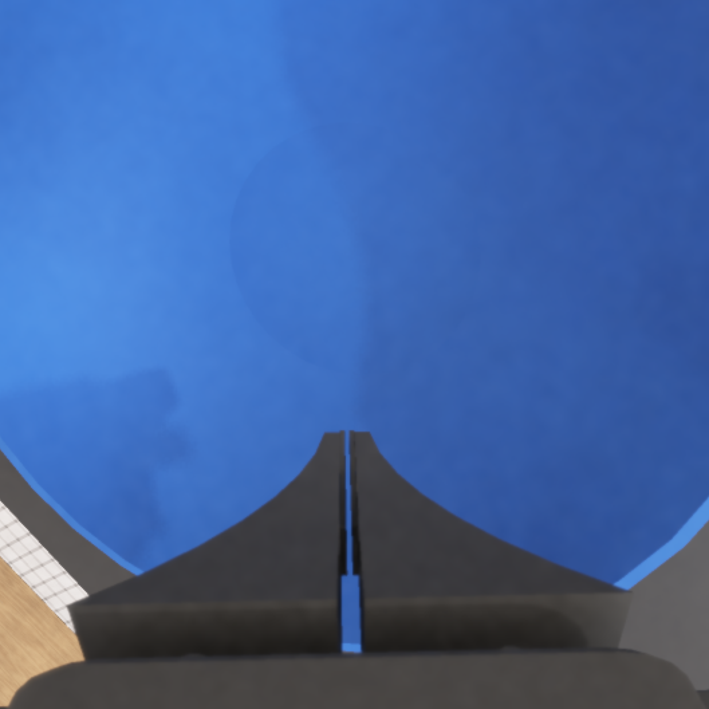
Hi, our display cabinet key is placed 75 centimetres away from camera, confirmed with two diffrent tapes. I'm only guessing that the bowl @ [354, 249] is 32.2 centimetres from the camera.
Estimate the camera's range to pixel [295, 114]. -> 15.7 centimetres
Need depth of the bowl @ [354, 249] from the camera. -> 17 centimetres
